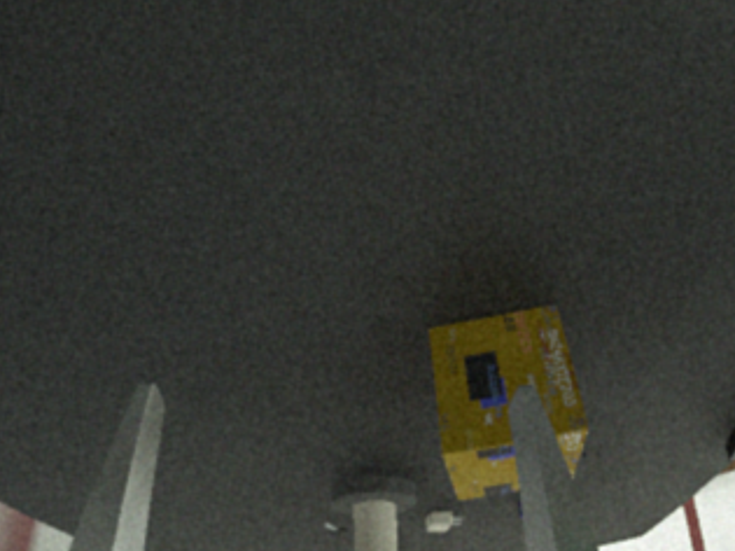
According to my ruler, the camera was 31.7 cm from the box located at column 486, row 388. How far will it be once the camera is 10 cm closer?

21.7 cm

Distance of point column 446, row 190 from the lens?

26.3 cm

